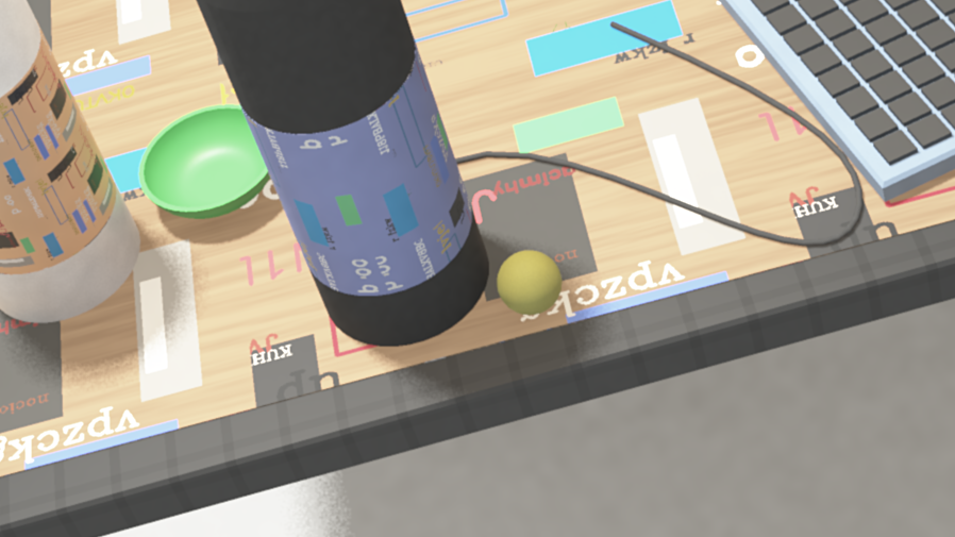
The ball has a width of 31 mm.
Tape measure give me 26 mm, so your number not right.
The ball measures 26 mm across.
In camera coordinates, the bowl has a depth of 1075 mm.
